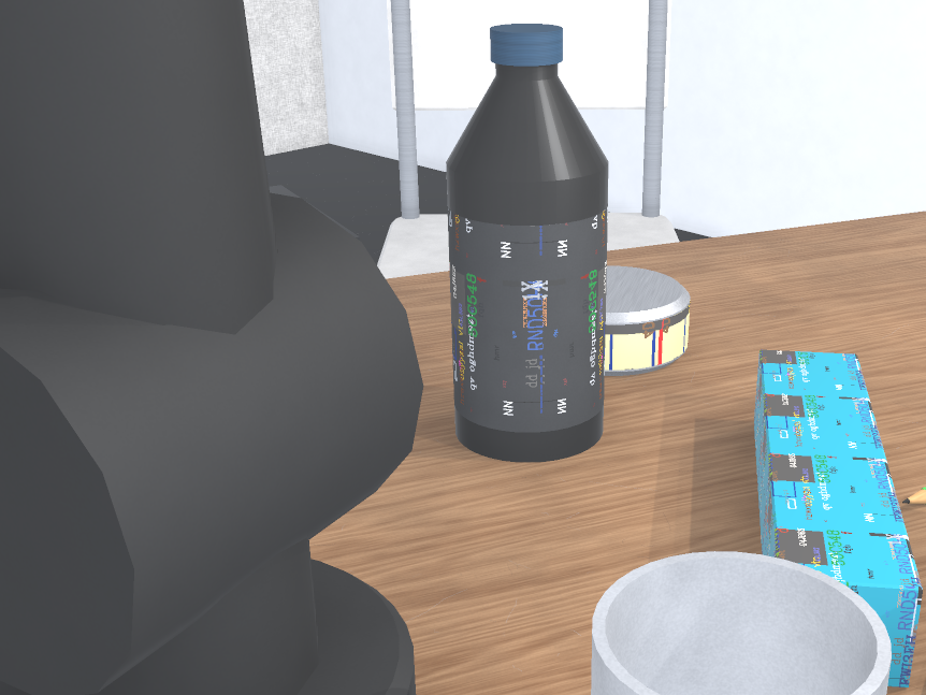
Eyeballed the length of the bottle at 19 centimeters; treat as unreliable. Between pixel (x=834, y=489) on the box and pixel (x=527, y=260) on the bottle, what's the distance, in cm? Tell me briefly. About 15.7 centimeters, straight-line.
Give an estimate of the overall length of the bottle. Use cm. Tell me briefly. 18.7 centimeters.
